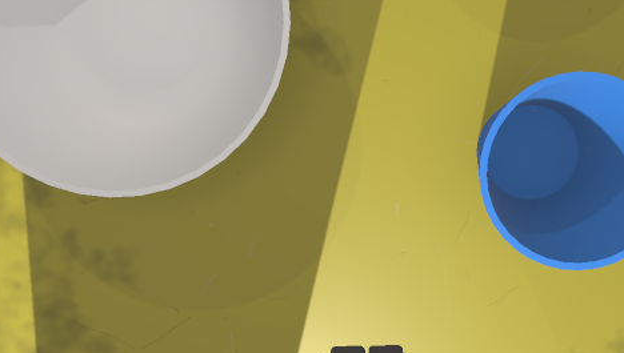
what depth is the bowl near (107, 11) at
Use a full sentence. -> The distance from the camera to the bowl near (107, 11) is 316mm.
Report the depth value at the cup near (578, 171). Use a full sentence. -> In camera coordinates, the cup near (578, 171) has a depth of 296mm.
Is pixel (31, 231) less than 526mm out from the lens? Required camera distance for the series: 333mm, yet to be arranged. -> Yes
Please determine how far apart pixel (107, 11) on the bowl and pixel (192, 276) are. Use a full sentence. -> The 3D distance between pixel (107, 11) on the bowl and pixel (192, 276) comes to 145mm.
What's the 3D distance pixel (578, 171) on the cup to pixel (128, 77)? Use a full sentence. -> From pixel (578, 171) on the cup to pixel (128, 77) it is 237mm.
